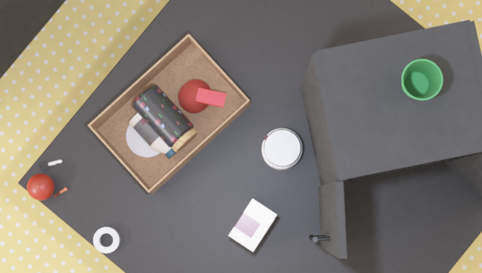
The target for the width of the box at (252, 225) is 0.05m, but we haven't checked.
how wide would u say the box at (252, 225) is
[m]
around 0.06m

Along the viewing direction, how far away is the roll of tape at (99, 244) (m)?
around 2.62m

